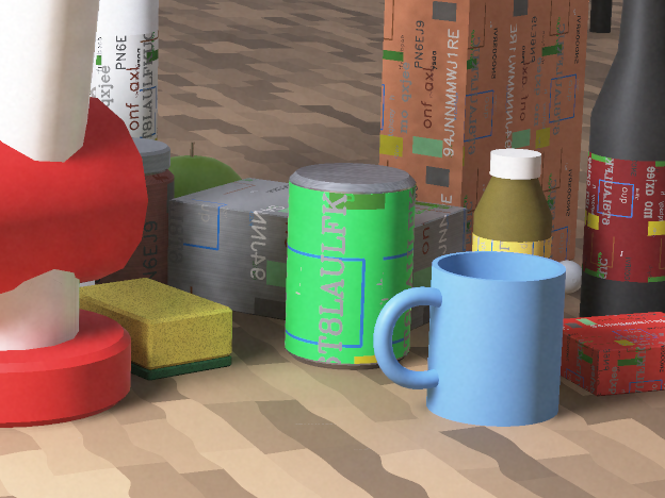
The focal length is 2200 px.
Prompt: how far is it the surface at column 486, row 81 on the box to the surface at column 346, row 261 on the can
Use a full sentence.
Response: The vector from the surface at column 486, row 81 on the box to the surface at column 346, row 261 on the can has a length of 23.9 cm.

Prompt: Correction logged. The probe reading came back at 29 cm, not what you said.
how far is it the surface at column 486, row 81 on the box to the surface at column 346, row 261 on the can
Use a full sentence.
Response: The vector from the surface at column 486, row 81 on the box to the surface at column 346, row 261 on the can has a length of 29 cm.

